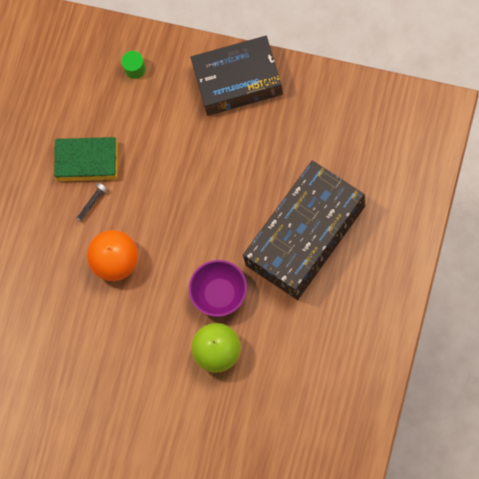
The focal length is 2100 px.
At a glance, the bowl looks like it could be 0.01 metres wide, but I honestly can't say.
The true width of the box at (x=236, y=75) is 0.12 metres.
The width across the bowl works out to 0.08 metres.
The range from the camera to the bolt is 3.1 metres.
